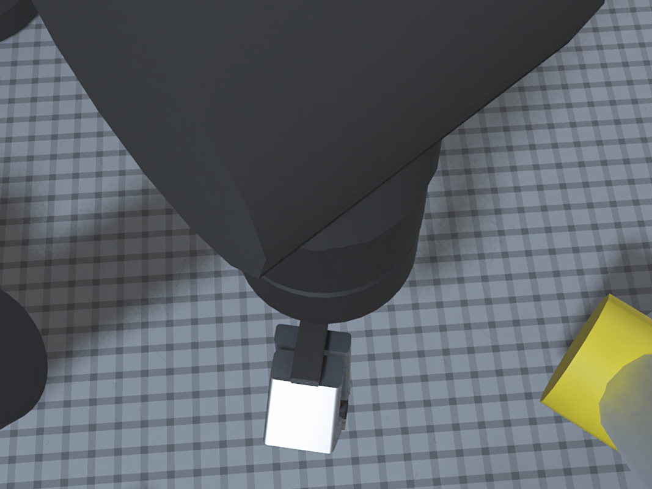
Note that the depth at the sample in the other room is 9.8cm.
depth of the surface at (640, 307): 62.1cm
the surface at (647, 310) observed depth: 62cm
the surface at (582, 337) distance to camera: 51.3cm
